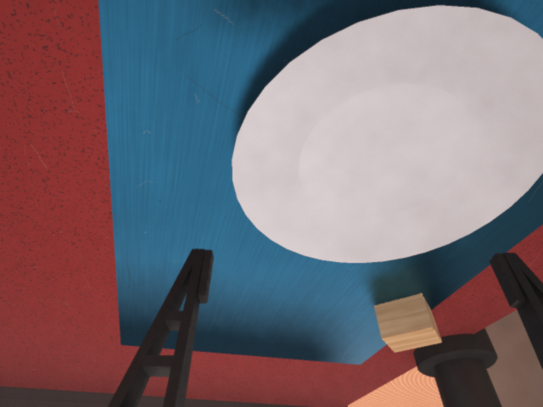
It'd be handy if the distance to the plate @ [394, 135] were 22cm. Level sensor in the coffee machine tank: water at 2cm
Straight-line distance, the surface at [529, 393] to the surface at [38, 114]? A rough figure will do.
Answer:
It's about 78cm.
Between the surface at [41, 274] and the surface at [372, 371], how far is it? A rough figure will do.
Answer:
Somewhere around 42cm.
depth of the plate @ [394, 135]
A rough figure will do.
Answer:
19cm.
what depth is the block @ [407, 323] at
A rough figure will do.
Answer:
It's 32cm away.
